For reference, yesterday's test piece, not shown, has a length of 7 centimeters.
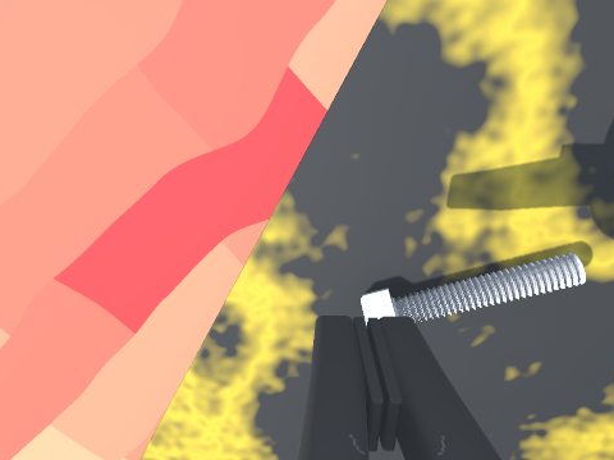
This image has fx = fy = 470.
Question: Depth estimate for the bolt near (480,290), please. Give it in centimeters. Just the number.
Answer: 17.2

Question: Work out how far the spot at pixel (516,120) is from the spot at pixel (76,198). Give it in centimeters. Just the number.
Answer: 16.1

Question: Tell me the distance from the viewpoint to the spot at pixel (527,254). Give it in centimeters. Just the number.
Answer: 18

